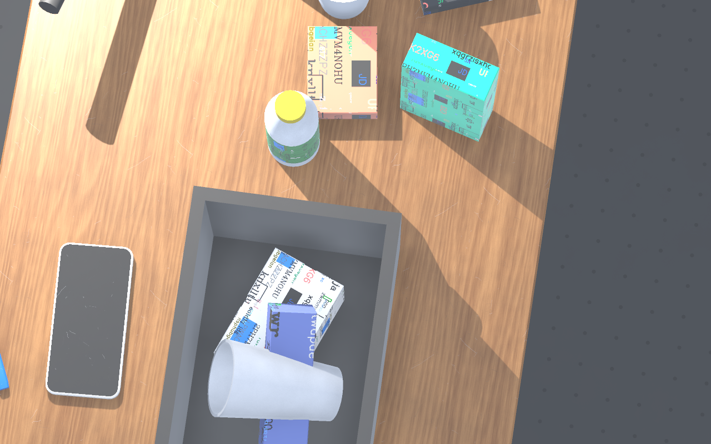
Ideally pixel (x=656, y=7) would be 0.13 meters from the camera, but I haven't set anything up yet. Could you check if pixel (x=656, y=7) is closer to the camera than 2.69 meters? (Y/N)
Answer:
N
